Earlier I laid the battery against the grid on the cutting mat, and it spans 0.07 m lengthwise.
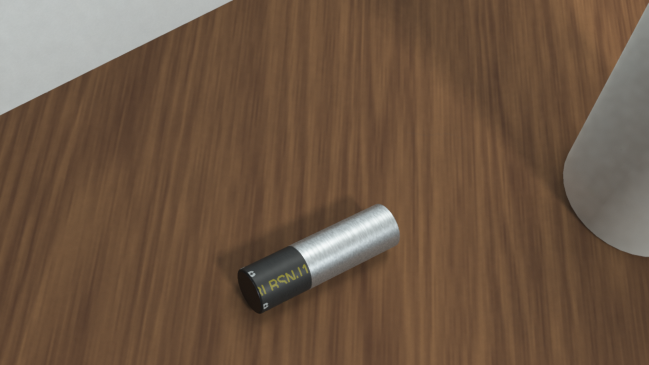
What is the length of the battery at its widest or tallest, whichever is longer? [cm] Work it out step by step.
True span = 7.0 cm, as given
There's nothing to calculate: the length is 7.0 cm.
